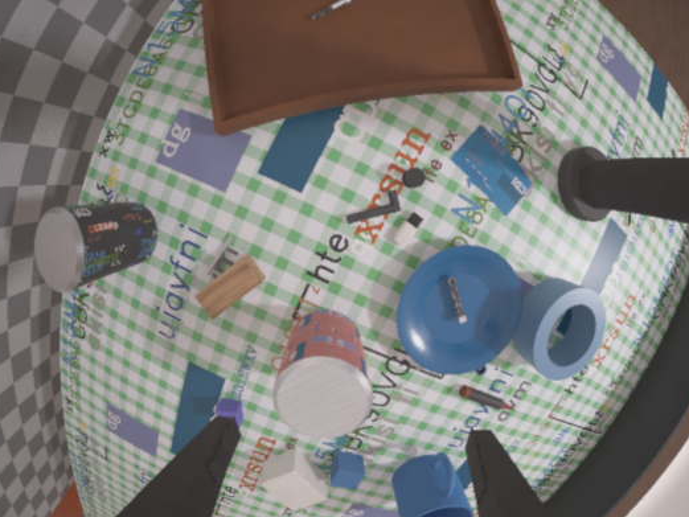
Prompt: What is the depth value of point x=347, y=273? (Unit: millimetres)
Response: 306

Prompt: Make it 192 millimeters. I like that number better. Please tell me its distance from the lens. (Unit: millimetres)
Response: 306

